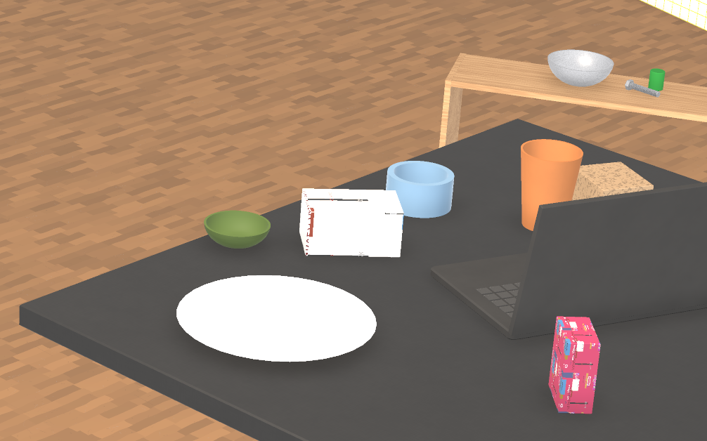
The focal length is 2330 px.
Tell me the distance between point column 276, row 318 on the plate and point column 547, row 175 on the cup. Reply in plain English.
0.49 meters
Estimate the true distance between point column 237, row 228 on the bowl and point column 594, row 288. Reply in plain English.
Roughly 0.51 meters in a straight line.
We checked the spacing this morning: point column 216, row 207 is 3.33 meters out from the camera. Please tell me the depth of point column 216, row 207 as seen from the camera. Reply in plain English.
The stated value is 3.33 meters.
